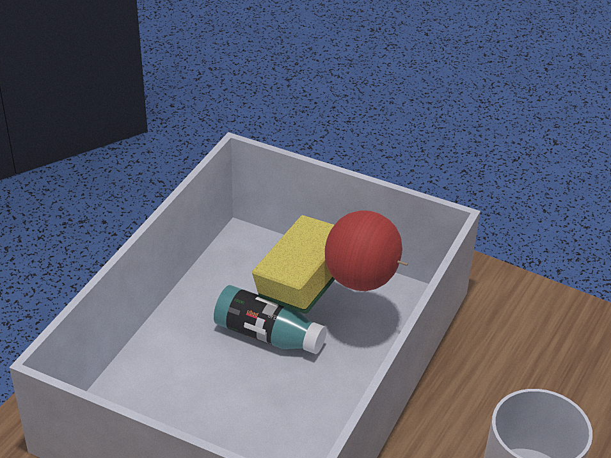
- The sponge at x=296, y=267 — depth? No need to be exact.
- 45 inches.
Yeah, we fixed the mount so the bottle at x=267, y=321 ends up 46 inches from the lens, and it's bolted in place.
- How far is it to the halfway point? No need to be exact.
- 23 inches.
